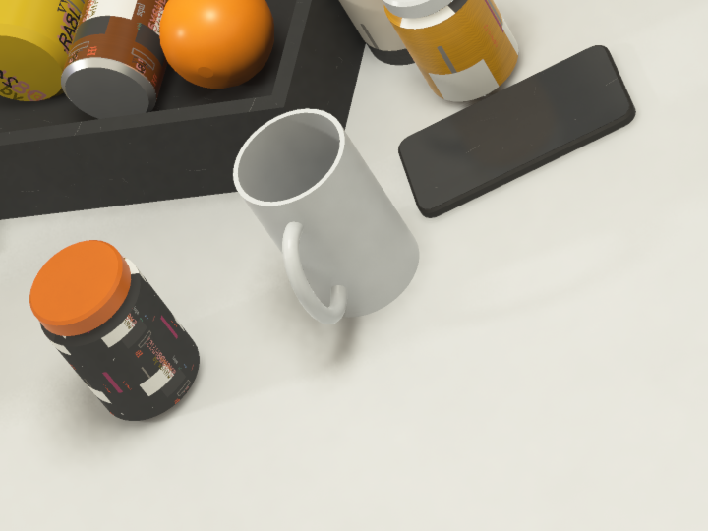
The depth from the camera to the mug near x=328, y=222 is 1.6 meters.
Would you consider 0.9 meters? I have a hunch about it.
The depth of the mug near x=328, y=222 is 1.6 meters.
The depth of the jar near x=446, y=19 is 1.7 meters.
